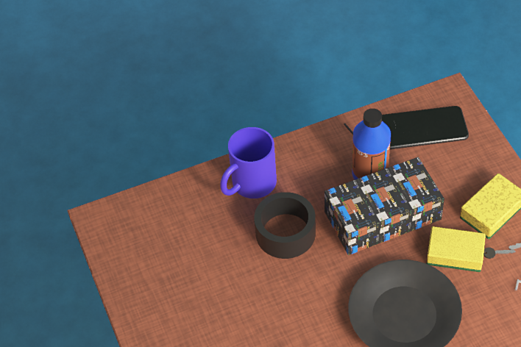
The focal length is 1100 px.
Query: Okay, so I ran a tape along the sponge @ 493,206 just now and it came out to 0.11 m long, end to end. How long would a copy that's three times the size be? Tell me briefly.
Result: Going by the figure you gave, it's 0.33 m.
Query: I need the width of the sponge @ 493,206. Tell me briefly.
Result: 0.07 m wide.
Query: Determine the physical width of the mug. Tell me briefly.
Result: 0.08 m wide.
